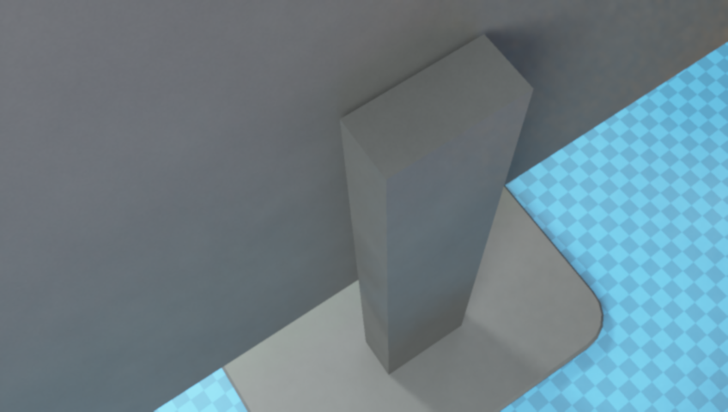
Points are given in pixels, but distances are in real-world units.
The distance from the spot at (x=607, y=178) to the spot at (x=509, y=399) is 17 centimetres.
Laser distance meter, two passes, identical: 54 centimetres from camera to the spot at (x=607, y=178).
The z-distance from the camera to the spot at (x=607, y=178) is 54 centimetres.
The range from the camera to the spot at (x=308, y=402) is 47 centimetres.
